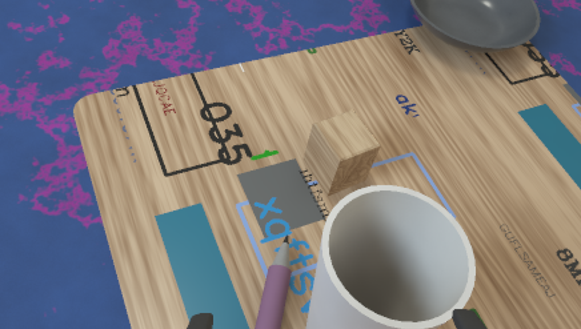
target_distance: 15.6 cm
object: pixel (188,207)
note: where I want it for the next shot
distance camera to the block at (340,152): 36.3 cm.
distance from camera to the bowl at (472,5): 53 cm.
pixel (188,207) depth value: 37.5 cm.
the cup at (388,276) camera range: 32.2 cm.
